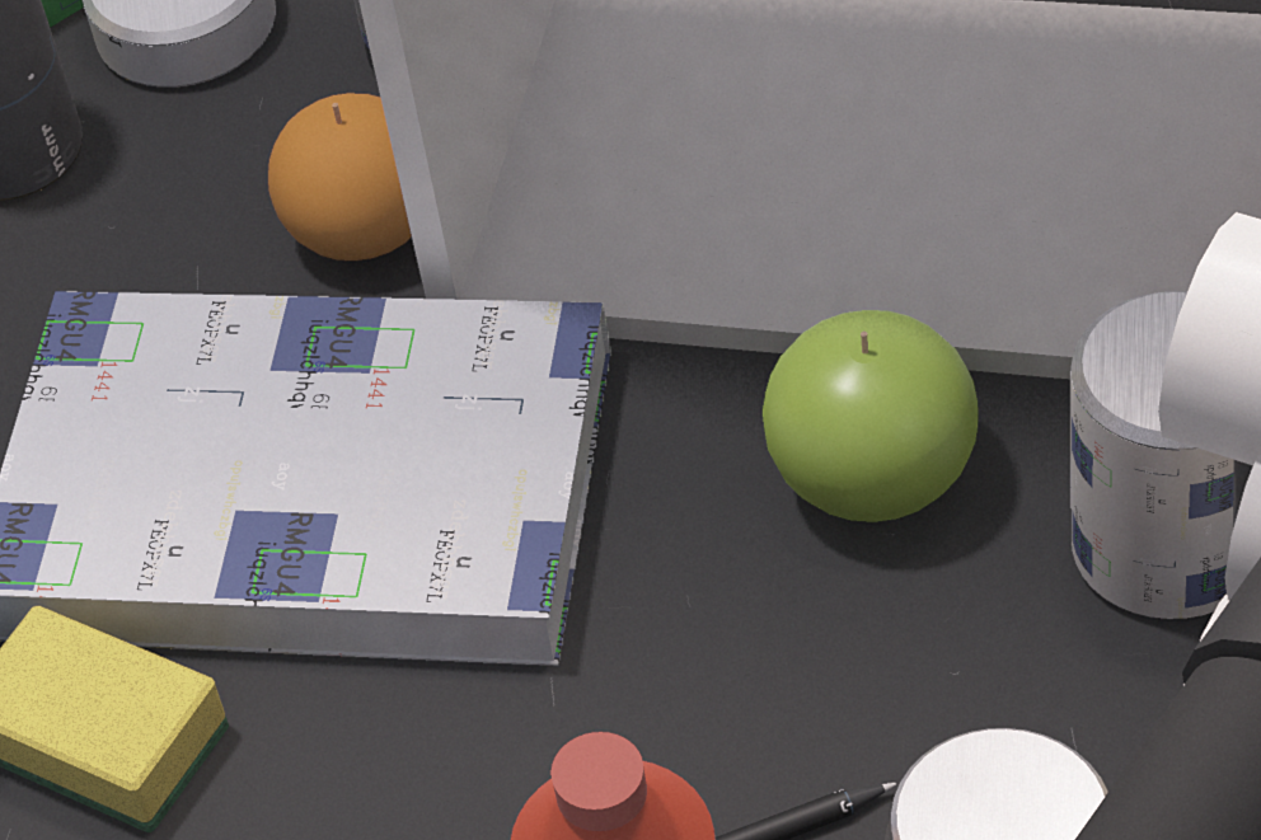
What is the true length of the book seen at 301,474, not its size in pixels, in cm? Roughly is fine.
24 cm.
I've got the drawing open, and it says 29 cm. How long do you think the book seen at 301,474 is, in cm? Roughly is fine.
29 cm.
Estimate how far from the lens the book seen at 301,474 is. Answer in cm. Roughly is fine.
164 cm.
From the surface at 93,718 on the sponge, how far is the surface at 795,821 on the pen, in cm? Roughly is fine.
33 cm.
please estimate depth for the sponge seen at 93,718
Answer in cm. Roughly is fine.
156 cm.
